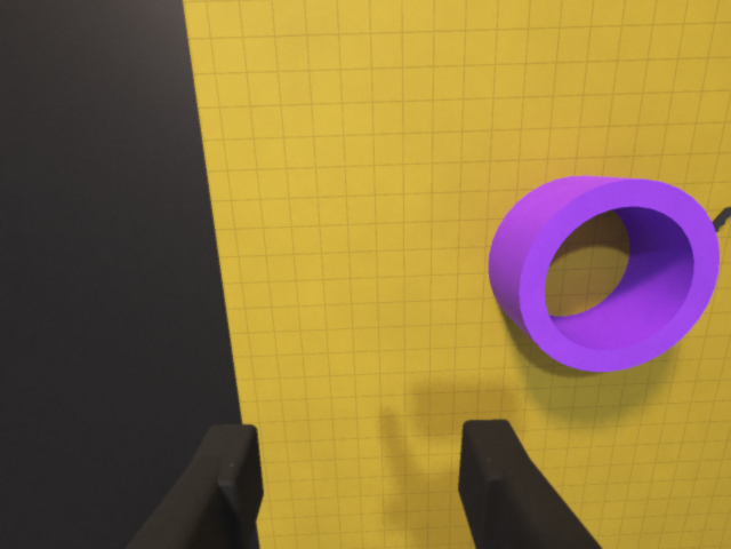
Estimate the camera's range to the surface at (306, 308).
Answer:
Approximately 24.9 cm.
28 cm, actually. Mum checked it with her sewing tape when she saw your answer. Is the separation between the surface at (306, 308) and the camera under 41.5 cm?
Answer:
Yes.
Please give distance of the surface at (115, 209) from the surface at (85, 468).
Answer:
Approximately 93 cm.
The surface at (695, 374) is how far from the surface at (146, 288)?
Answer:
Approximately 128.2 cm.
